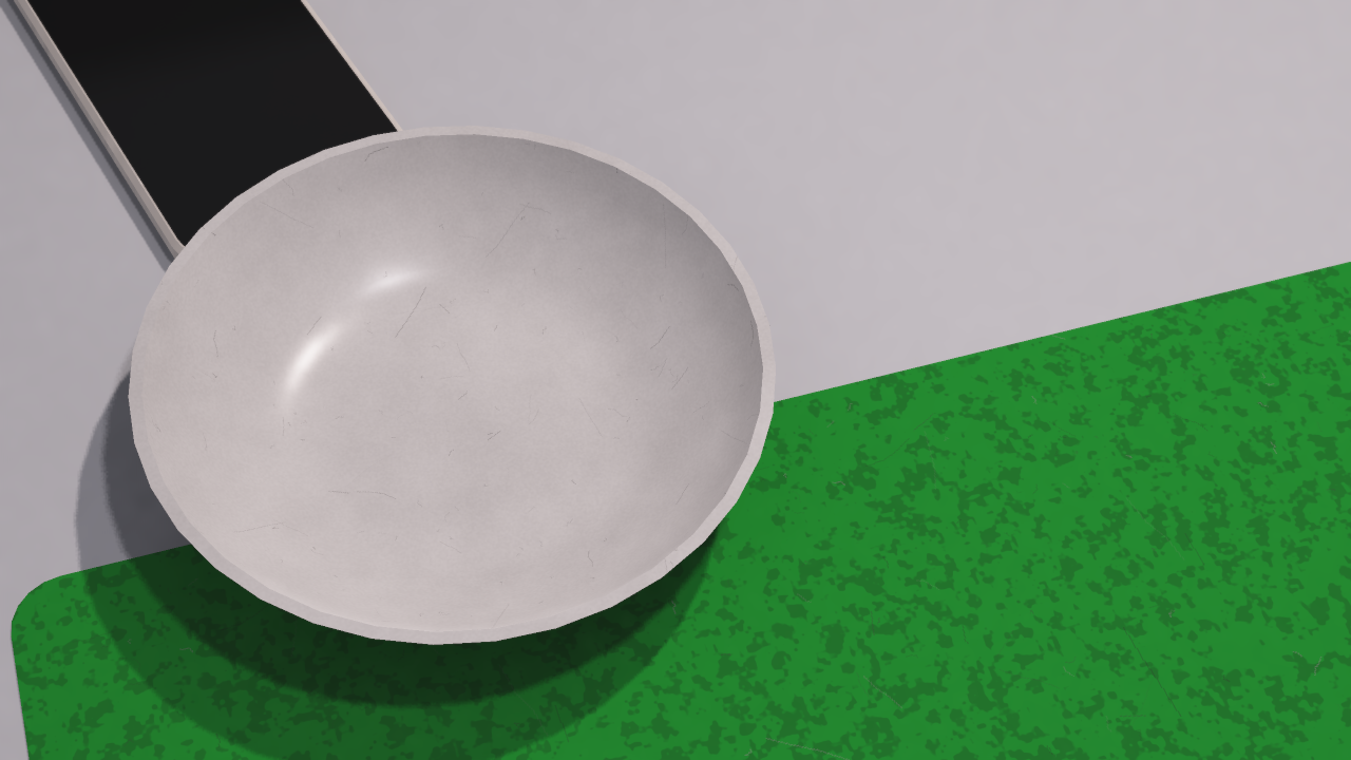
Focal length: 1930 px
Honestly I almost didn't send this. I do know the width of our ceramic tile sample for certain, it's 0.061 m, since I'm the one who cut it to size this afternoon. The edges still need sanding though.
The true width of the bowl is 0.147 m.
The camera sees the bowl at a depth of 0.476 m.
